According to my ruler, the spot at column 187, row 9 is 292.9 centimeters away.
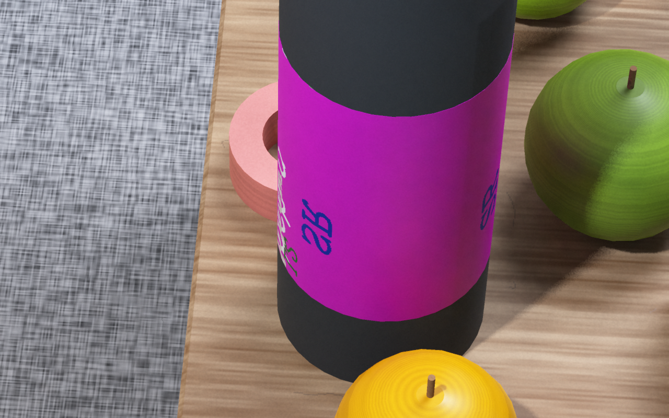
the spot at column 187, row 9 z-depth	292.9 centimeters
